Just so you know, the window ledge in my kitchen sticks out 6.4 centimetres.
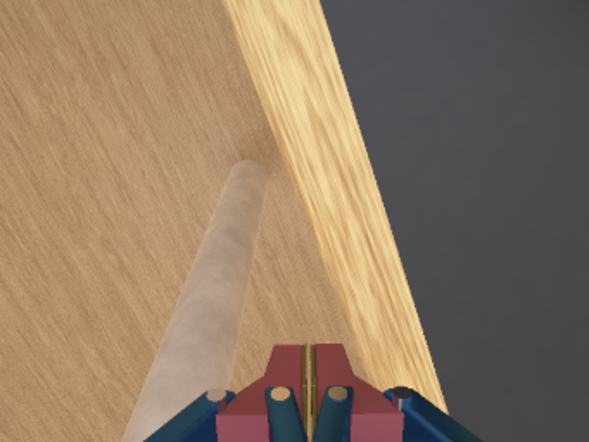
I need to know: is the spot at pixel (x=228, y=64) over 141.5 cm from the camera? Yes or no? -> No
